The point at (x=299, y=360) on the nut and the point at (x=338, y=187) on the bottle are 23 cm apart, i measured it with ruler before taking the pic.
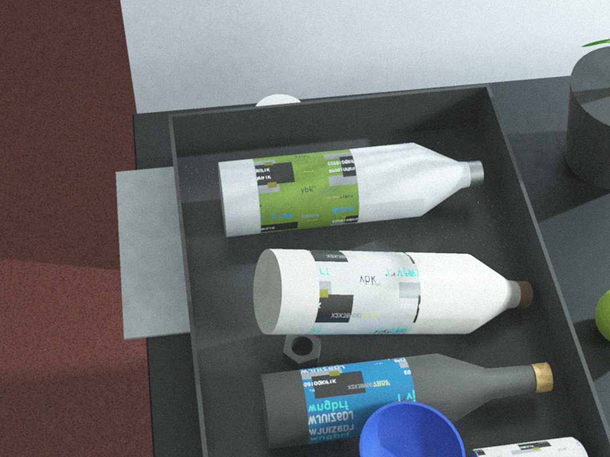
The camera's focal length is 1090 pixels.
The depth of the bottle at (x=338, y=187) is 139 cm.
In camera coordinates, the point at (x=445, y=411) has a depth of 123 cm.
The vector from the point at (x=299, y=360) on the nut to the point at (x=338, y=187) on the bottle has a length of 23 cm.
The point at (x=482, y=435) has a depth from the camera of 128 cm.
